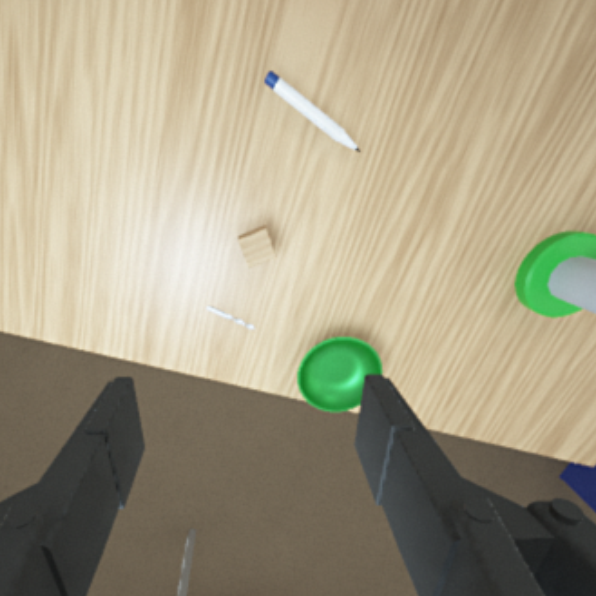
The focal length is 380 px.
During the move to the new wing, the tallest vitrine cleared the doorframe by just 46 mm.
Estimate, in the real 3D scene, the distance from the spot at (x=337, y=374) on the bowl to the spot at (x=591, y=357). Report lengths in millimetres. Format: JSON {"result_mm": 307}
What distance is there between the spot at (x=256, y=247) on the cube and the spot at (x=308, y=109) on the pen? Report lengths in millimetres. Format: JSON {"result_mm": 128}
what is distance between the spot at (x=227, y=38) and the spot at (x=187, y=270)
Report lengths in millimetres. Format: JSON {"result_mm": 207}
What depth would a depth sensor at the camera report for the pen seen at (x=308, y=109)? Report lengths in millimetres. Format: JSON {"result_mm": 382}
